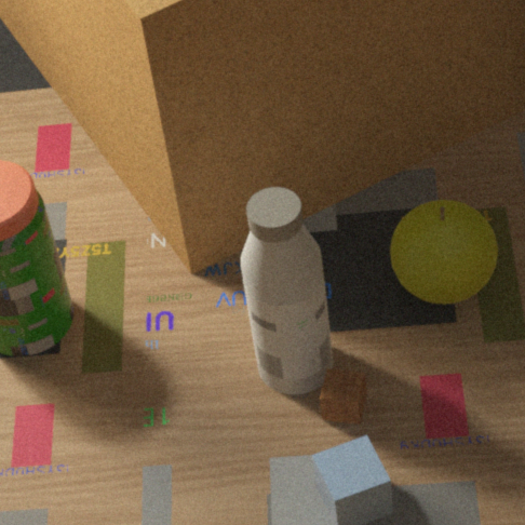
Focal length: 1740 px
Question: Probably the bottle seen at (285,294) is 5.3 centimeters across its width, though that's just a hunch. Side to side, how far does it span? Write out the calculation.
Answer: Depth ≈ 99.3 cm
Edge pixels: (247, 296), (324, 284)
Size in pixels = √((324 - 247)² + (296 - 284)²) = 78 px
Physical size = depth · size in pixels / focal length = 99.3 · 78 / 1740 = 4.5 cm
